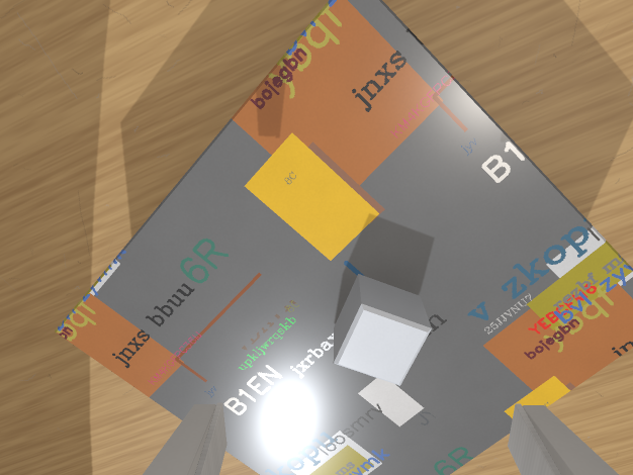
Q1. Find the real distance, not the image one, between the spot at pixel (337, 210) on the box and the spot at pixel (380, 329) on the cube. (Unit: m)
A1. 0.04m

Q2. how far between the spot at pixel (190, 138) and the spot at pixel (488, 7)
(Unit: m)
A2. 0.15m

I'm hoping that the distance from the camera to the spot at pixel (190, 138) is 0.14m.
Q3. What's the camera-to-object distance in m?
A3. 0.23m

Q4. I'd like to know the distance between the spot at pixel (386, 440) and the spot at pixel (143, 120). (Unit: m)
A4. 0.19m

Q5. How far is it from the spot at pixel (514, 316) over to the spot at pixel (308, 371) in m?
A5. 0.08m

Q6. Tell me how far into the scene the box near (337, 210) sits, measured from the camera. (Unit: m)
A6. 0.16m

